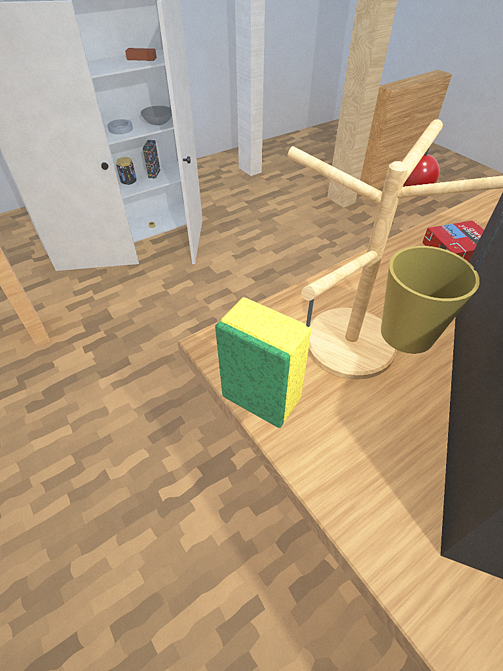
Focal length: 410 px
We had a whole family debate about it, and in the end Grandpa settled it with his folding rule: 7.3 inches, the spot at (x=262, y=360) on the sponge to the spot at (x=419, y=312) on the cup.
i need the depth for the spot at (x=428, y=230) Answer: 29.4 inches.
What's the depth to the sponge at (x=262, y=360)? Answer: 13.2 inches.
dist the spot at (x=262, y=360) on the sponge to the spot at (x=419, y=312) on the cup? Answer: 7.3 inches.
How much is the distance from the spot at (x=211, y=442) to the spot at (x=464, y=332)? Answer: 47.1 inches.
